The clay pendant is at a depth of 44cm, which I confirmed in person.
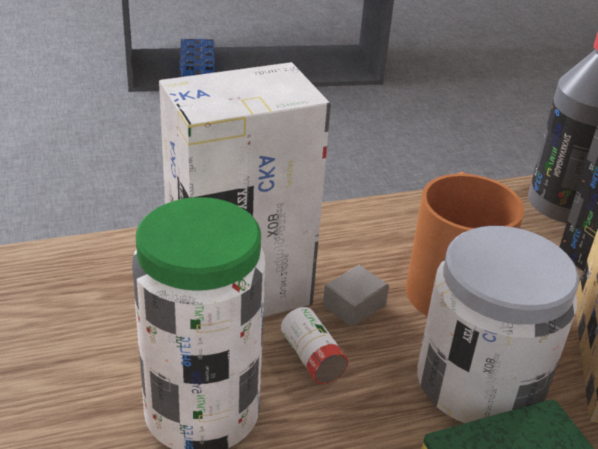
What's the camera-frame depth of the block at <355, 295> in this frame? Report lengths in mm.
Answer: 583 mm
